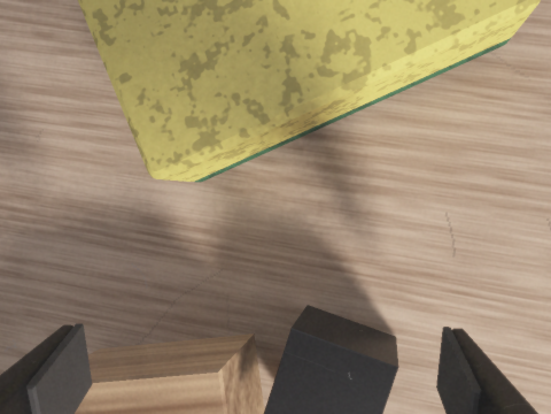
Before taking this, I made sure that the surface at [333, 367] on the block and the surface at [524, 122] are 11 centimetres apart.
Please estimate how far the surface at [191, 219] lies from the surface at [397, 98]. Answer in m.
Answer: 0.094
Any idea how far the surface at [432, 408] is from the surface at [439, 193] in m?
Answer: 0.081
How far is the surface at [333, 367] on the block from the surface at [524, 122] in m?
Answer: 0.11
